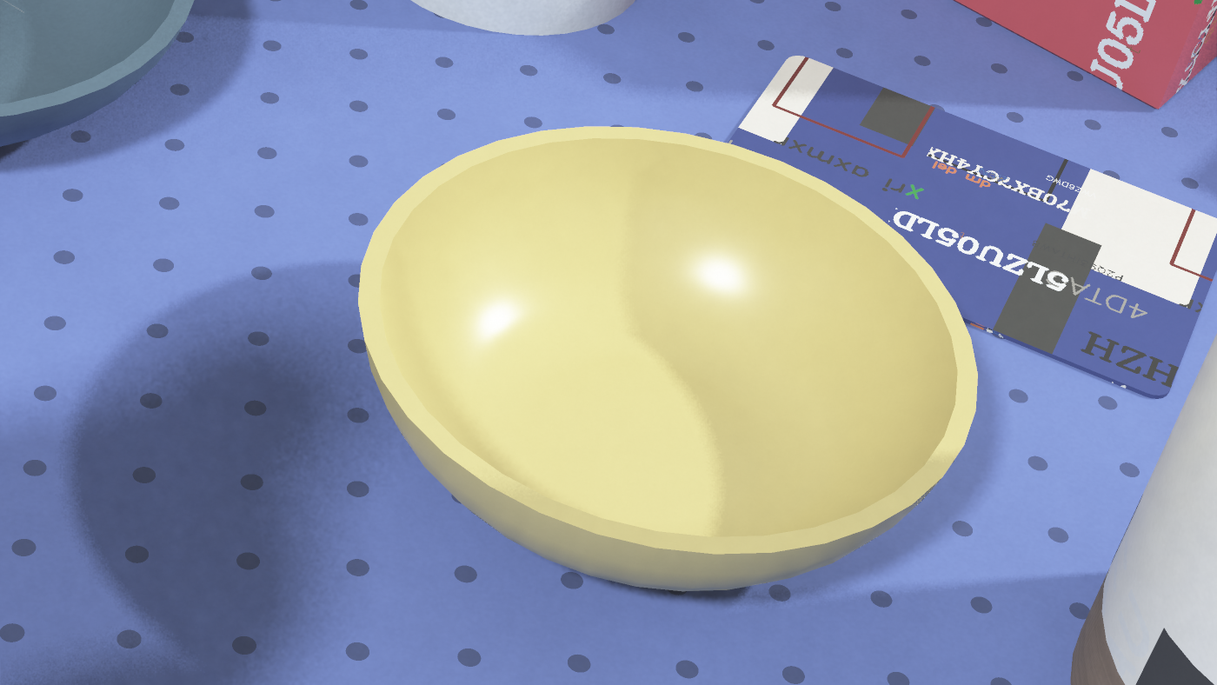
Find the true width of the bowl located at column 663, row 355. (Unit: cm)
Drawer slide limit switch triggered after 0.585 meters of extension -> Probably around 8.8 cm.
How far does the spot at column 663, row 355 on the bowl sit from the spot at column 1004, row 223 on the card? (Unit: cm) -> ~7.9 cm
